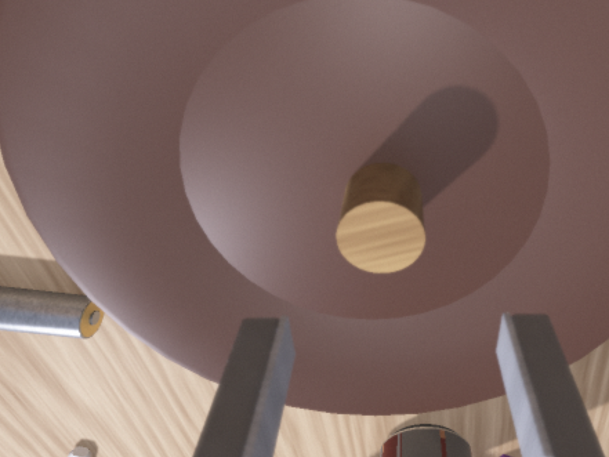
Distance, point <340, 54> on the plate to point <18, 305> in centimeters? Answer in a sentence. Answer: They're about 17.5 centimetres apart.
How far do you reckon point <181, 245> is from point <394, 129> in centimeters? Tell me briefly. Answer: ~9.8 centimetres
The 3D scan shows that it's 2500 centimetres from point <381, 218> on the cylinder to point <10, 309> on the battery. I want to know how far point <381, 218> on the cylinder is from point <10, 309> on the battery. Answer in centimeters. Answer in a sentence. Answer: 2500 centimetres can't be right. It looks like about 16.9 centimetres.
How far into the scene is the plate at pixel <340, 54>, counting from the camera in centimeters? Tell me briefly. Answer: Roughly 13.5 centimetres from the viewpoint.
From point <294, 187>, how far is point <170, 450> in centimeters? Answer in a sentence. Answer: I get 21.4 centimetres.
